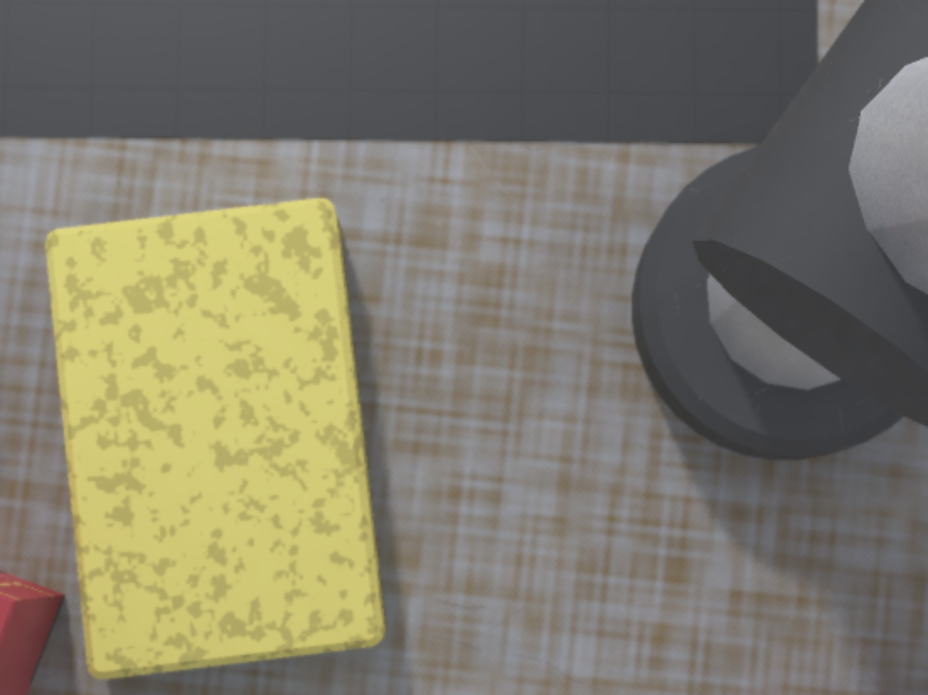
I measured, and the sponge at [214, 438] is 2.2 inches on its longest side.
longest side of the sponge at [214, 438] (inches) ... 2.2
